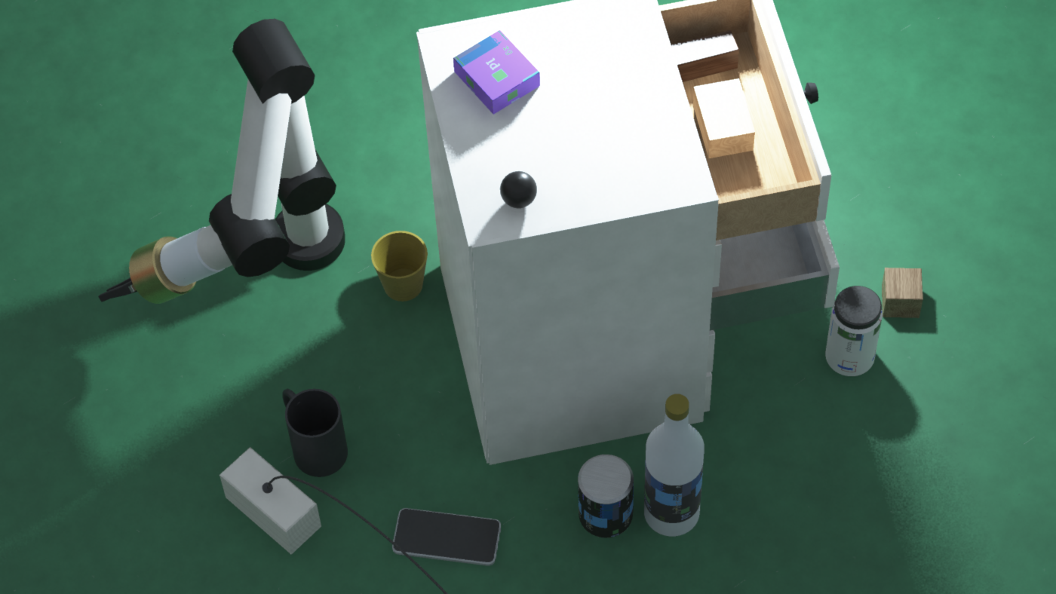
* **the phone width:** 0.07 meters
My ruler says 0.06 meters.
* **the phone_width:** 0.06 meters
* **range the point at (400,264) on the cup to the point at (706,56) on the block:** 0.59 meters
